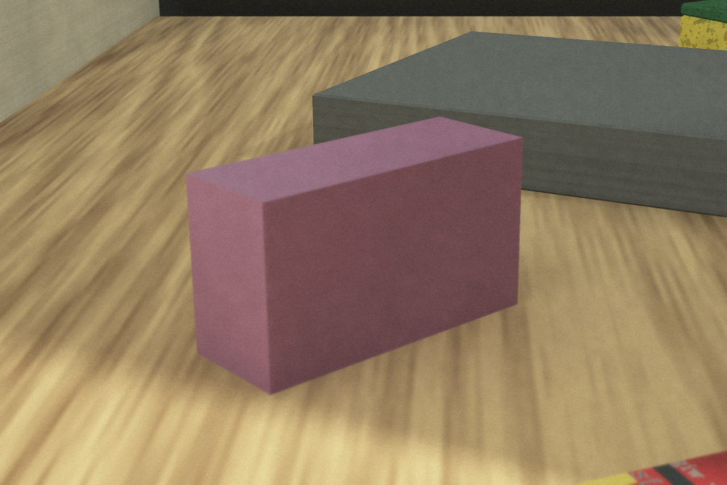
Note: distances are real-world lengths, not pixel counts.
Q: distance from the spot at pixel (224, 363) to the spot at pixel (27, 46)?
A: Close to 33 centimetres.
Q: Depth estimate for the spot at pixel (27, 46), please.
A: Its depth is about 58.7 centimetres.
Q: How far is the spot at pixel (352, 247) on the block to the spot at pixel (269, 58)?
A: About 40.5 centimetres, straight-line.
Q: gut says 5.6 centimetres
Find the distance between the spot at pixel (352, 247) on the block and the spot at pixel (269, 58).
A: Approximately 40.5 centimetres.
